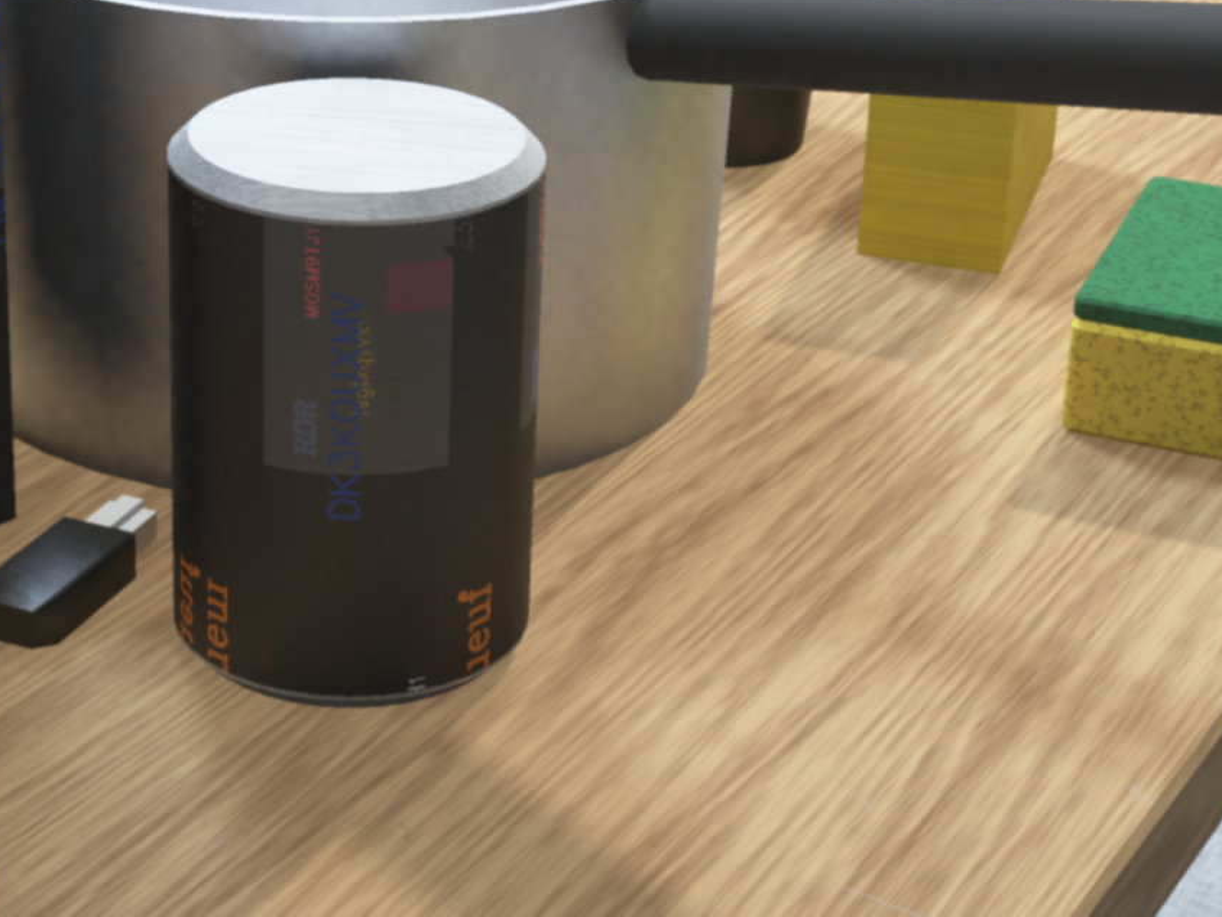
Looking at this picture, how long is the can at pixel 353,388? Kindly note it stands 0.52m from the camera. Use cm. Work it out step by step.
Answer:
Depth = 52.0 cm (given)
Endpoints: (356, 80), (356, 707)
Apparent size = 707 − 80 = 627 px
Focal length ≈ 3090 px
Actual size = depth × apparent size ÷ focal length = 52.0 × 627 ÷ 3090 = 10.6 cm
